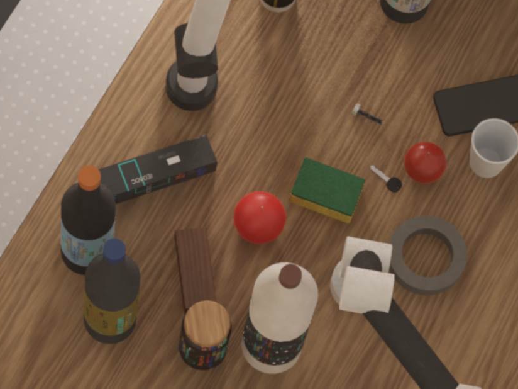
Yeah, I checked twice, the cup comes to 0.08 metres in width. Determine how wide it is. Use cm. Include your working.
Physical size = 8.0 cm (as stated)
There's nothing to calculate: the width is 8.0 cm.
